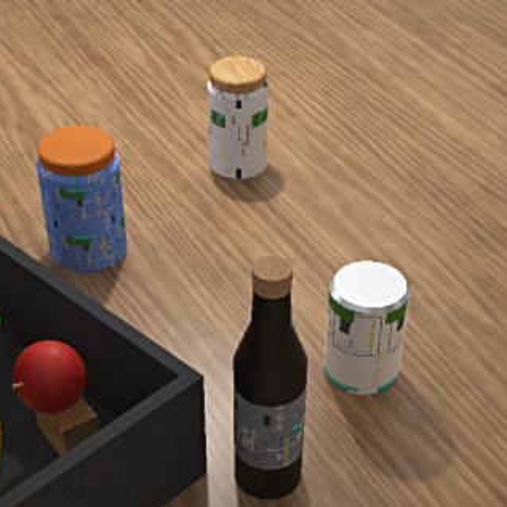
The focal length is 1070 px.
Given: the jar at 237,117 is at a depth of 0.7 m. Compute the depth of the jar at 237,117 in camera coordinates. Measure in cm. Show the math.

Distance ≈ 70.0 cm (given)
No estimate is needed, so the answer is 70.0 cm.
